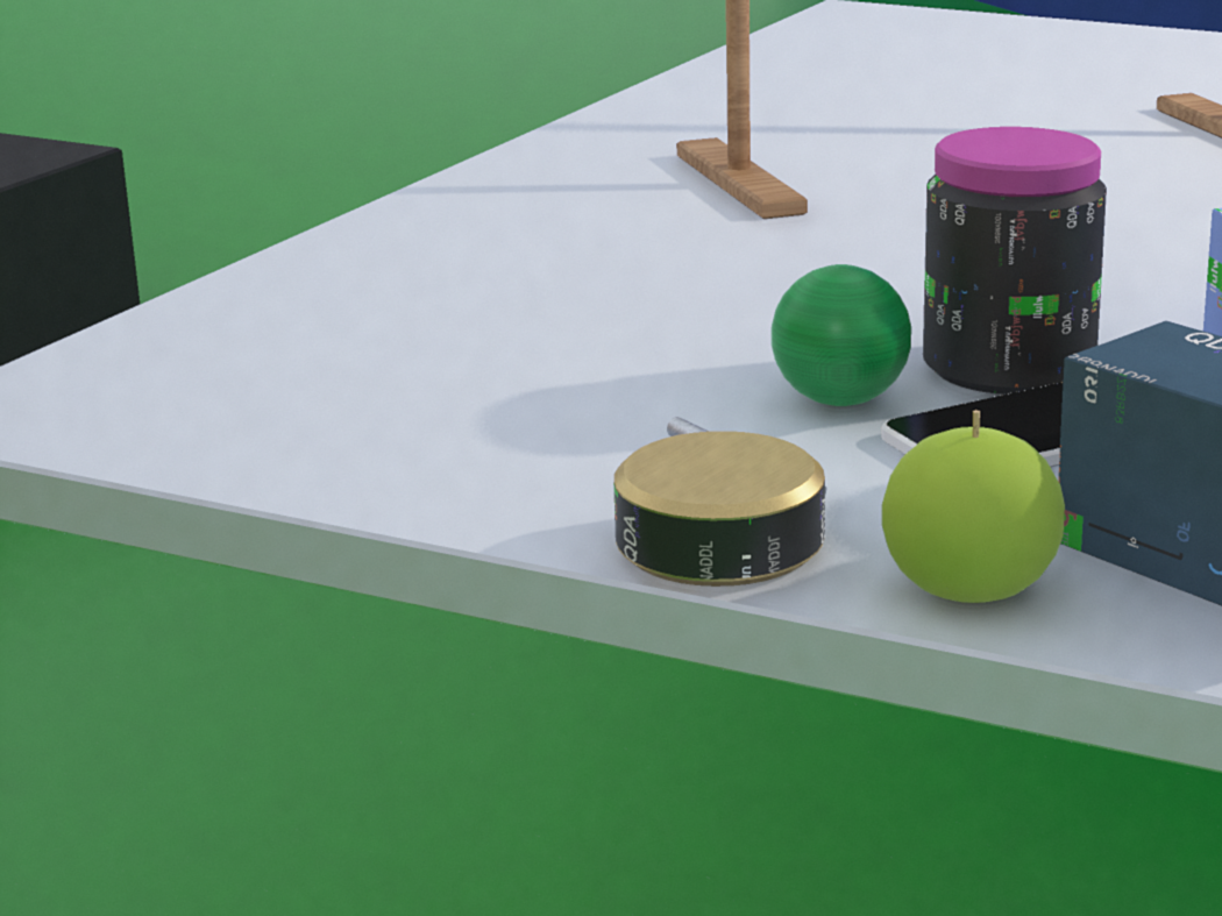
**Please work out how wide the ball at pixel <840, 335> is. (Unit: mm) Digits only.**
65

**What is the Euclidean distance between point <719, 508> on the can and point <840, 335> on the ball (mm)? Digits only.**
180

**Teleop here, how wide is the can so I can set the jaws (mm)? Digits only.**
83

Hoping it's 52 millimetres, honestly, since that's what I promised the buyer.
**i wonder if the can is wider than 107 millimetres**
Nope.

